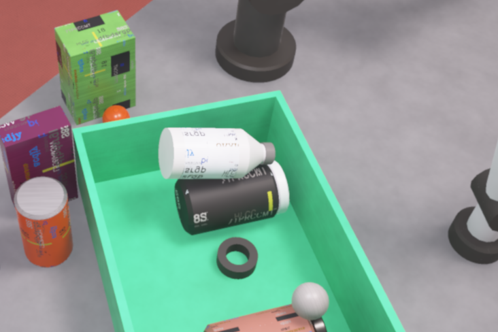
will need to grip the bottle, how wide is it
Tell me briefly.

2.5 inches, roughly.

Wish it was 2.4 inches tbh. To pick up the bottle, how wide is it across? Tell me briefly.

I'd put it at 2.5 inches.

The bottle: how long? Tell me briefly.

It comes to about 6.1 inches.

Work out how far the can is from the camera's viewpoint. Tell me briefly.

Roughly 36 inches from the viewpoint.

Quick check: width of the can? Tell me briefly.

2.5 inches or so.

